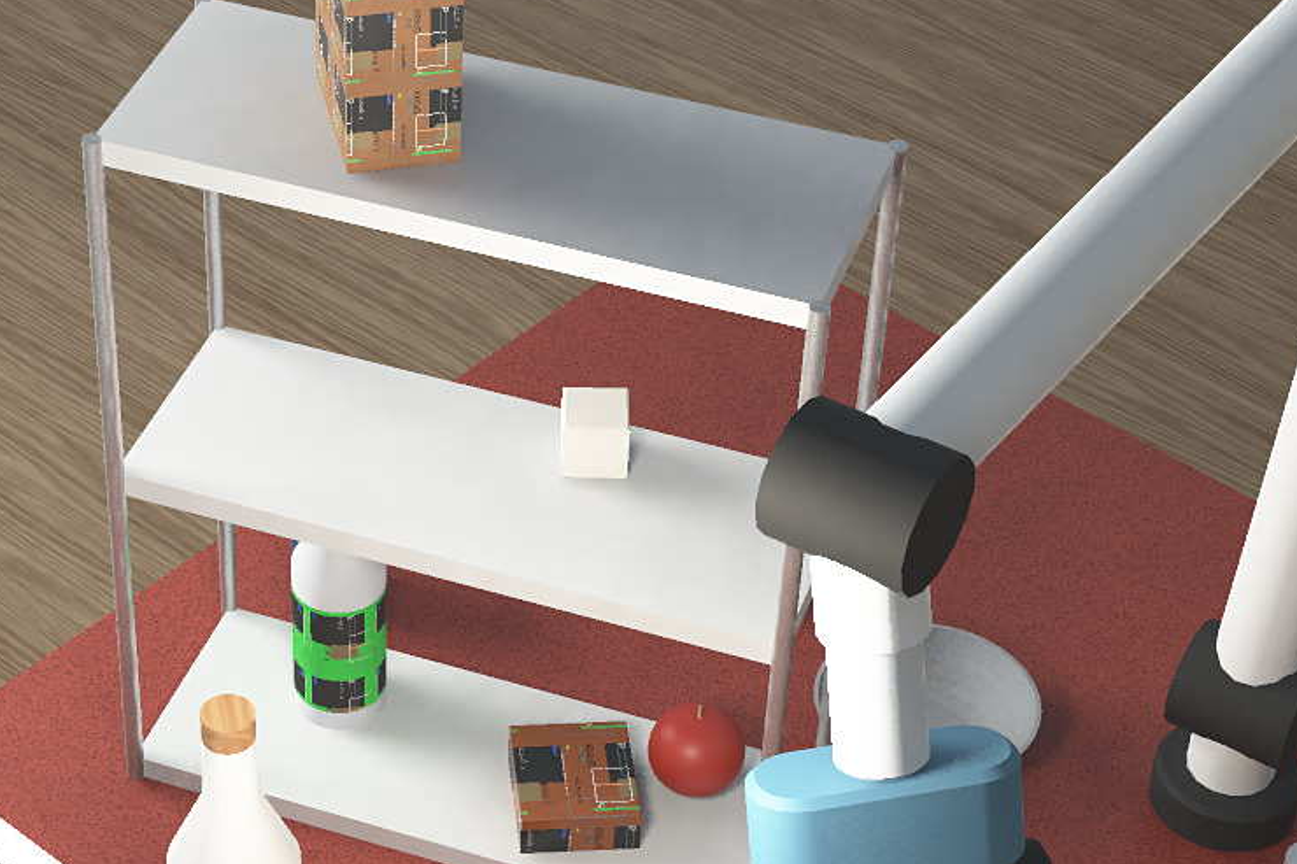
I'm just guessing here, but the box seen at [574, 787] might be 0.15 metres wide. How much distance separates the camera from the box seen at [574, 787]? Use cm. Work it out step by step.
Actual size ≈ 7.8 cm
Edge pixels: (511, 789), (634, 784)
Size in the image = sqrt((634 - 511)^2 + (789 - 784)^2) = 123 px
Focal length ≈ 3400 px
Distance = focal length * actual size / size in the image = 3400 * 7.8 / 123 = 215.6 cm
